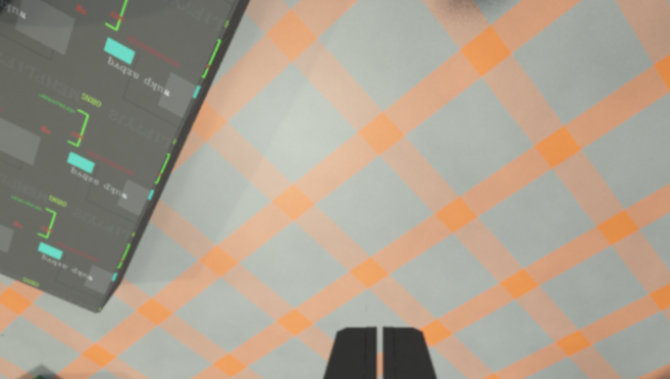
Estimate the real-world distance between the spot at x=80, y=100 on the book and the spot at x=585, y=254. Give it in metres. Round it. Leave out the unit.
0.22
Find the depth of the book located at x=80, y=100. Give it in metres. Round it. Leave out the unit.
0.19
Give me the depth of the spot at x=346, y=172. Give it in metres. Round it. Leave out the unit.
0.21
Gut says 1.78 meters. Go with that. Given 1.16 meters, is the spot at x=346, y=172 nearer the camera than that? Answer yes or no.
yes
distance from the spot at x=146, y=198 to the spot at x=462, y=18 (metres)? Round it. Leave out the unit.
0.14
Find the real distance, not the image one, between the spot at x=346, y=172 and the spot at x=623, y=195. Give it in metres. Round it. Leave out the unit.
0.12
